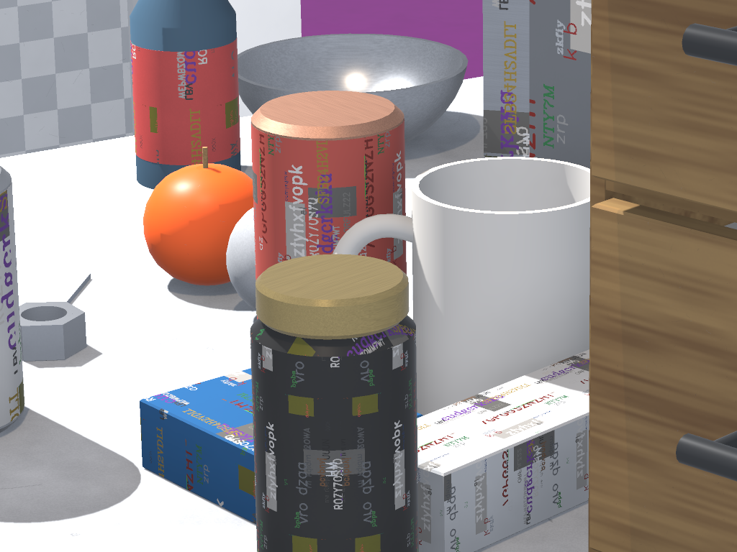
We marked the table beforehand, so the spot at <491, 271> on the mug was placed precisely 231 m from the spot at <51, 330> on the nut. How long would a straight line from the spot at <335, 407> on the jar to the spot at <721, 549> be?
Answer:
149mm
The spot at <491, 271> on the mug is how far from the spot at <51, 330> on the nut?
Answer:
About 231mm, going by the photo. Is 231 m a typo?
